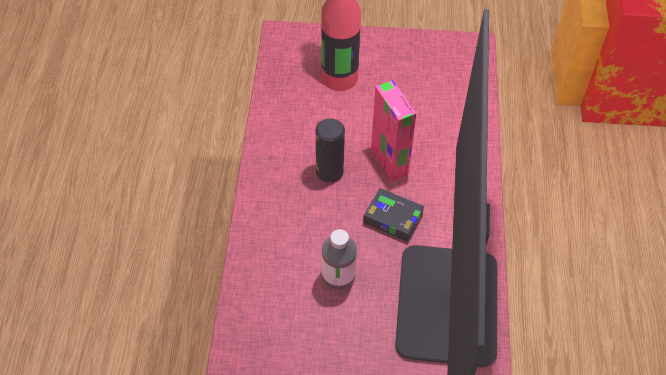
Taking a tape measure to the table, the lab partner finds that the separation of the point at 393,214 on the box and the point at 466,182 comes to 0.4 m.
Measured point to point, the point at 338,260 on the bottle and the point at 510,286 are 1.8 m apart.
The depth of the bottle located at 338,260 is 2.1 m.
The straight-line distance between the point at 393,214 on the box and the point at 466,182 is 0.4 m.
